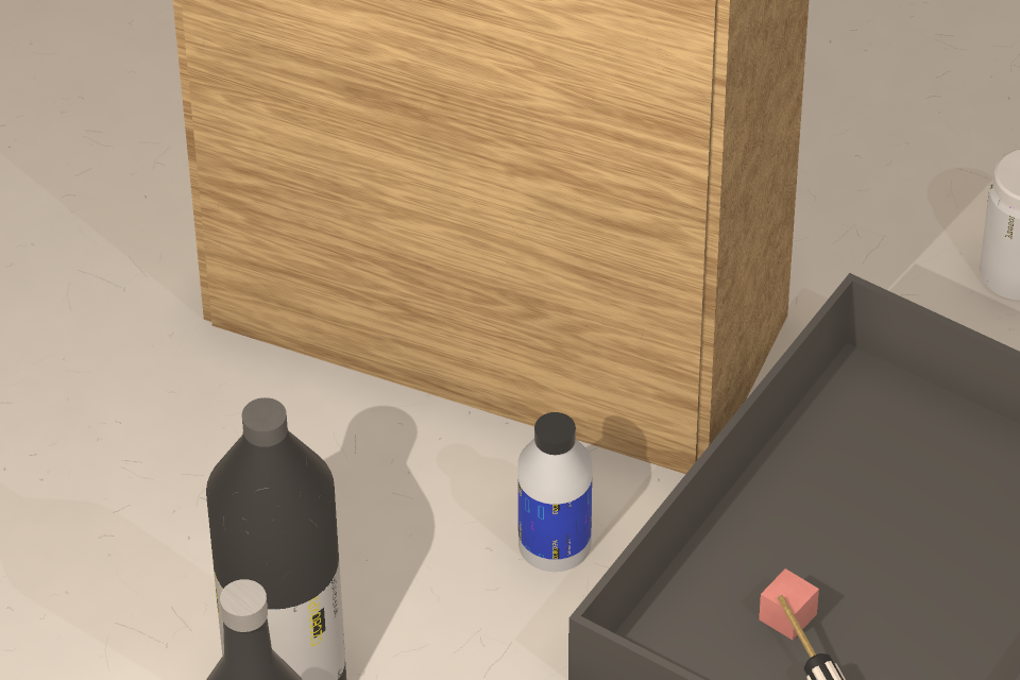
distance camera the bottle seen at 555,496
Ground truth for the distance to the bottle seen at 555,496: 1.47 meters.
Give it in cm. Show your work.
Distance ≈ 147.0 cm (given)
No estimate is needed, so the answer is 147.0 cm.
